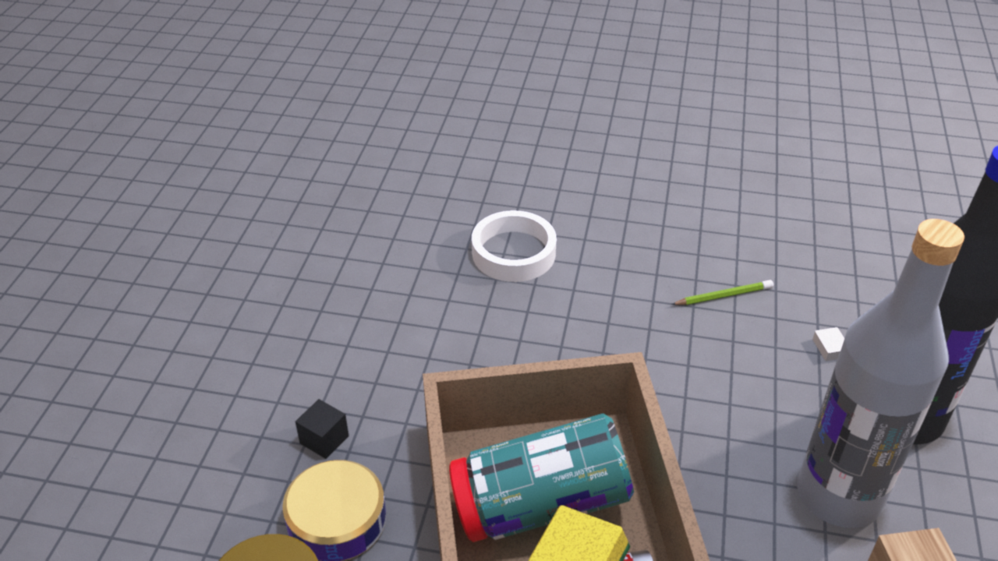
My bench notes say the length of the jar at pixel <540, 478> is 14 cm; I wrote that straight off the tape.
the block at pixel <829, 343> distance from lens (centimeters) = 101
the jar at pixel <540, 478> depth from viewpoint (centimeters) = 81
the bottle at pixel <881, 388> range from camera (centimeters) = 75
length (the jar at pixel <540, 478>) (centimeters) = 14
